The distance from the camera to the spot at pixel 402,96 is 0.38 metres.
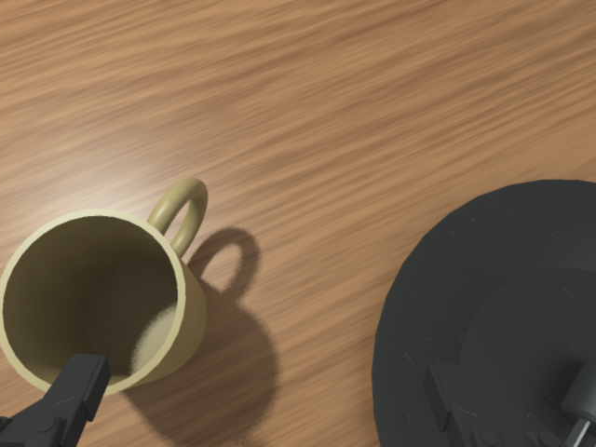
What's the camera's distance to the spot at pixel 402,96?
0.38 metres
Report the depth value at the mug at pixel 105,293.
approx. 0.309 metres
